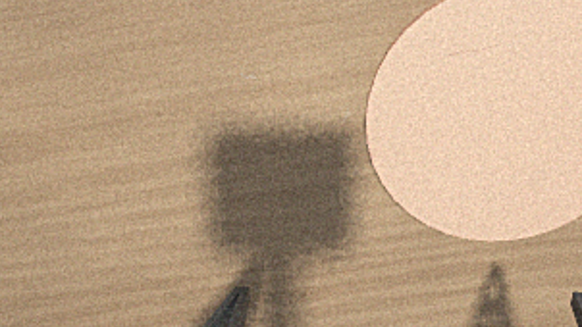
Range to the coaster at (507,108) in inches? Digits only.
8.1

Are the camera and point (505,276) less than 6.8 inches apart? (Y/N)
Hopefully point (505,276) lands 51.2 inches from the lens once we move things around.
N.

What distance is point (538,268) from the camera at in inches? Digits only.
9.4

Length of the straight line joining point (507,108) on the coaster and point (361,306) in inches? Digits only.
4.2

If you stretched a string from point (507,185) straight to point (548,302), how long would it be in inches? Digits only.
2.5

